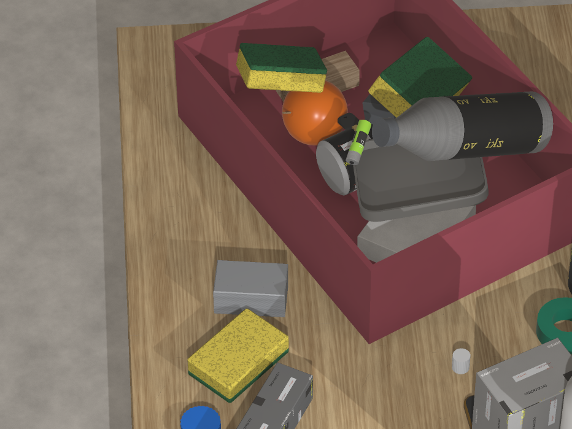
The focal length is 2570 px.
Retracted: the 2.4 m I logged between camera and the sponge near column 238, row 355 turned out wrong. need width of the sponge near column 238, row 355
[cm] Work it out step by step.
Distance from the camera ≈ 270.4 cm
Edges: (218, 332), (258, 378)
Apparent size = sqrt((258 - 218)^2 + (378 - 332)^2) = 61 px
True size = distance from the camera * apparent size / focal length = 270.4 * 61 / 2570 = 6.4 cm
